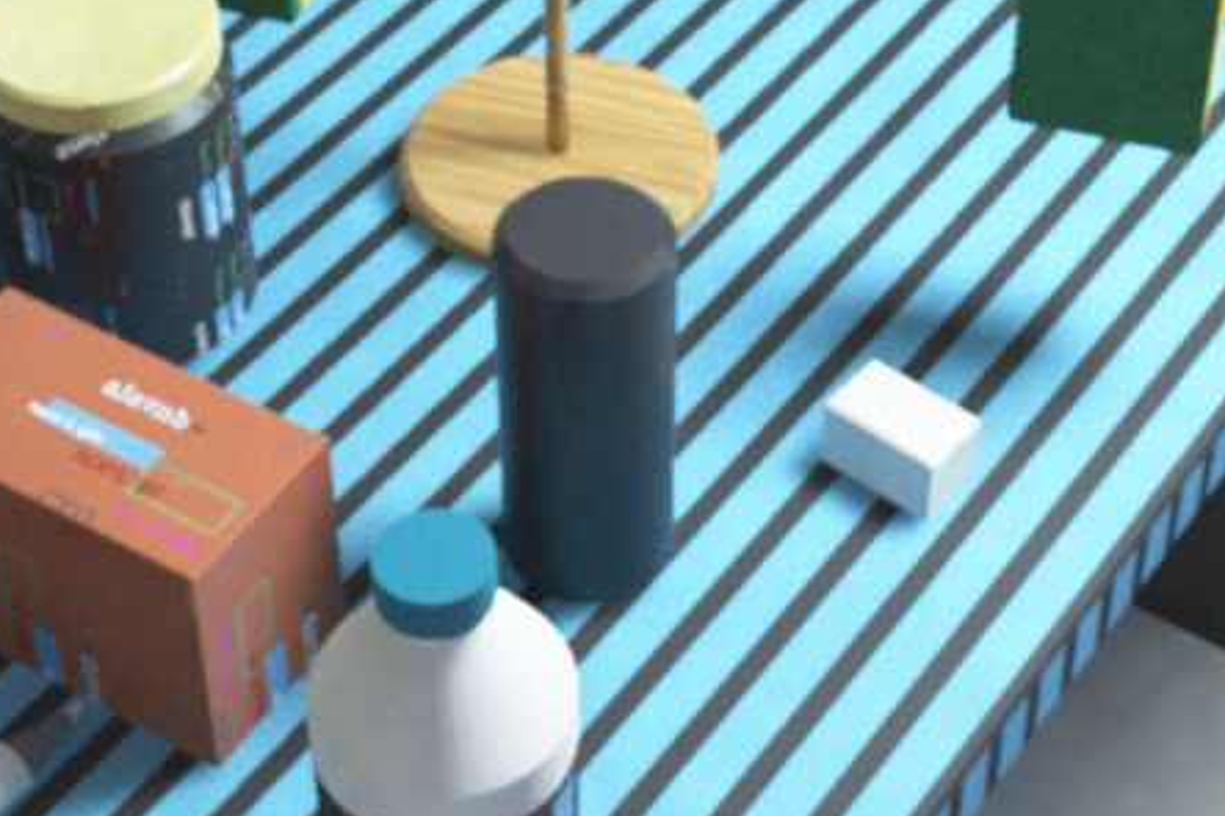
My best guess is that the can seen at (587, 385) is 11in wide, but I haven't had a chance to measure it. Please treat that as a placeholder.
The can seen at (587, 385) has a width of 2in.
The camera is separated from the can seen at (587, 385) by 33.2in.
